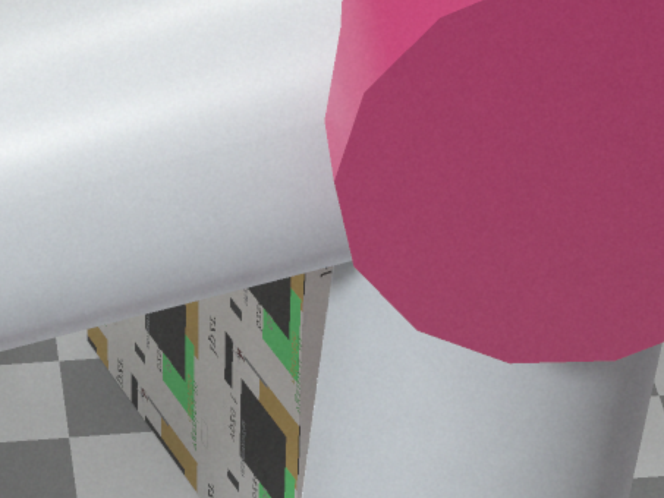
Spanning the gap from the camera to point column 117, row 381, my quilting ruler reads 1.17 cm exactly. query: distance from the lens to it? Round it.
Roughly 1.17 metres. The 1.17 cm figure must have the wrong number or unit.
